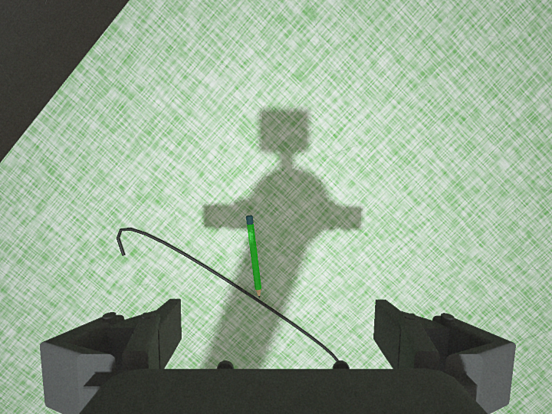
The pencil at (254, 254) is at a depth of 14 inches.
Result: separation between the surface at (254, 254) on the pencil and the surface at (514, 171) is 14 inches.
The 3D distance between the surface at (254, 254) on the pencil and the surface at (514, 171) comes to 14 inches.
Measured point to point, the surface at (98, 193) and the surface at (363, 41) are 15 inches apart.
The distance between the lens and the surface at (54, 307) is 15 inches.
